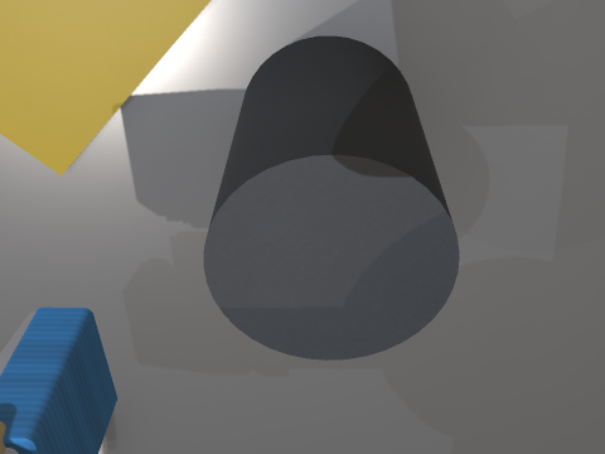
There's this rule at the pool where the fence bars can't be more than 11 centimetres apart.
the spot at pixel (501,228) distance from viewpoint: 16.4 centimetres
